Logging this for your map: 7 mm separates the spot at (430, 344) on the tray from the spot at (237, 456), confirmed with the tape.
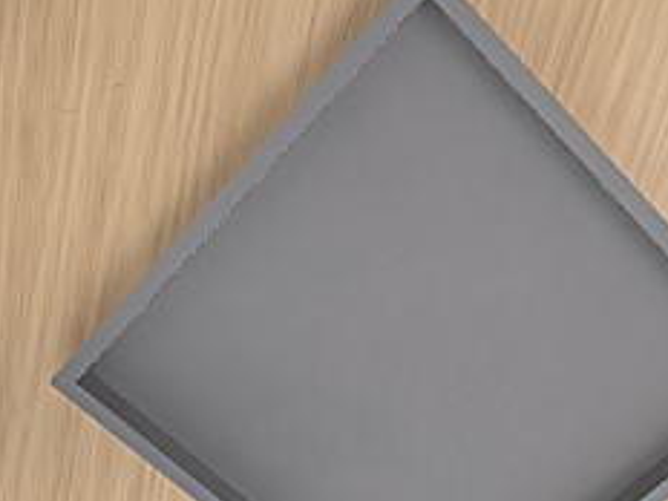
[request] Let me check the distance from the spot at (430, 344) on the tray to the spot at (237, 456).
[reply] It looks closer to 7 cm, so I'd double-check that 7 mm.
